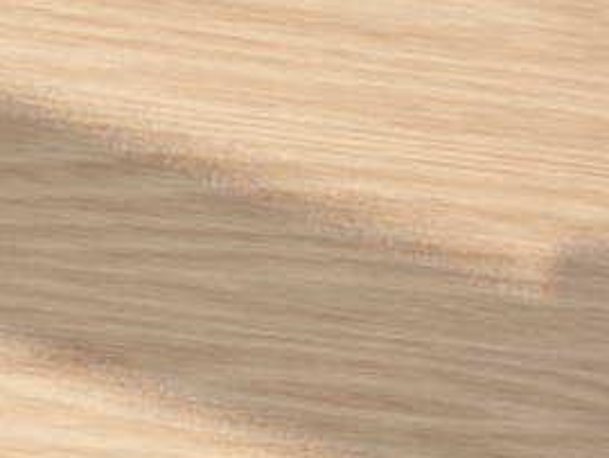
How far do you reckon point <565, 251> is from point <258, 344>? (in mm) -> Roughly 109 mm.
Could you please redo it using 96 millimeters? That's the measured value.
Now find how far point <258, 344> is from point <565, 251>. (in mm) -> 96 mm.
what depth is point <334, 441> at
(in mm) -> Roughly 287 mm.
